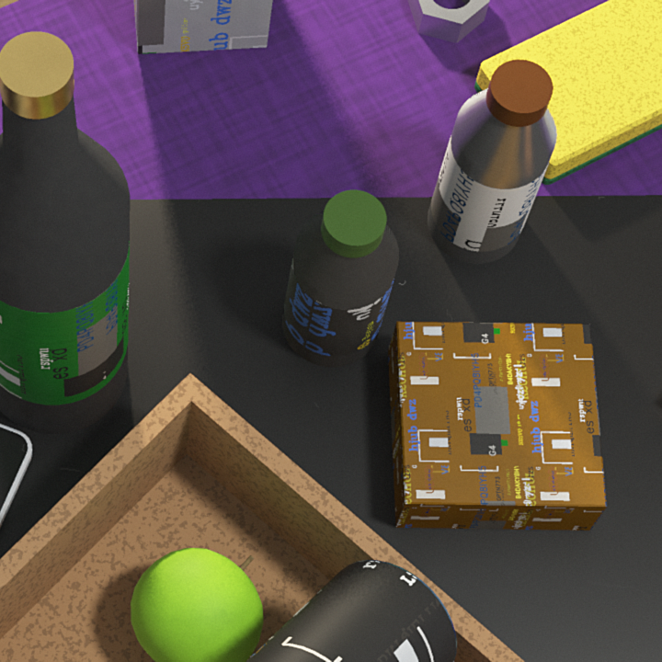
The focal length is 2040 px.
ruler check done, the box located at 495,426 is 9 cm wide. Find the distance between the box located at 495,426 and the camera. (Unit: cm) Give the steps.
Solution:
Actual size = 9.0 cm, as given
Opposite edges: (392, 426), (599, 426)
Size in pixels = 599 - 392 = 207 px
Depth = focal length · actual size / size in pixels = 2040 · 9.0 / 207 = 88.7 cm
